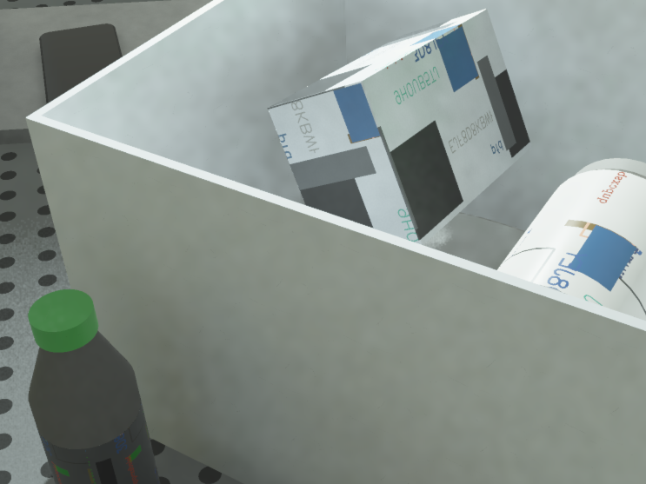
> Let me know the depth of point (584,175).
53.8 centimeters.
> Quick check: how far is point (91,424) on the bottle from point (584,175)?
28.3 centimeters.
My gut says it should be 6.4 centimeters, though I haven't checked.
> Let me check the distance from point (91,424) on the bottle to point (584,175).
28.3 centimeters.
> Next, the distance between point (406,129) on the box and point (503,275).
16.7 centimeters.
